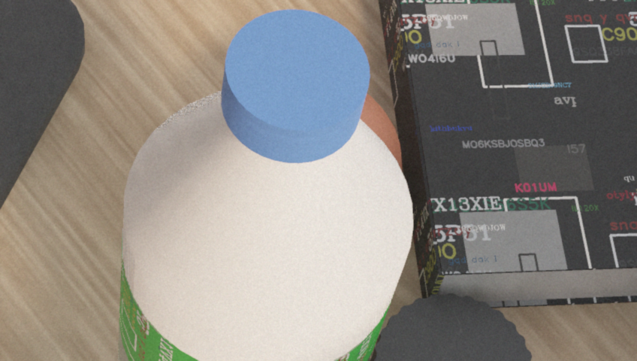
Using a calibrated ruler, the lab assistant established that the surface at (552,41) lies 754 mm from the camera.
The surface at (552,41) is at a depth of 754 mm.
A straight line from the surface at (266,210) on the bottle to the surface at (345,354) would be 77 mm long.
